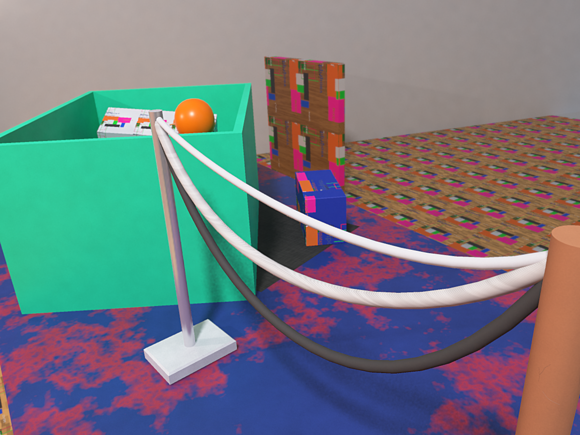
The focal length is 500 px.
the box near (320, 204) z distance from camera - 75.6 centimeters
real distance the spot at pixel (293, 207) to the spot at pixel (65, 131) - 40.8 centimeters
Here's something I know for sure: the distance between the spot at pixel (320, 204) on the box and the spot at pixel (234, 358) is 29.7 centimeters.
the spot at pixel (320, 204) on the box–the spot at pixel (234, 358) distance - 29.7 centimeters
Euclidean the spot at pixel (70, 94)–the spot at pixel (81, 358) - 336.9 centimeters
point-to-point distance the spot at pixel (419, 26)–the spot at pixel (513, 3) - 93.9 centimeters
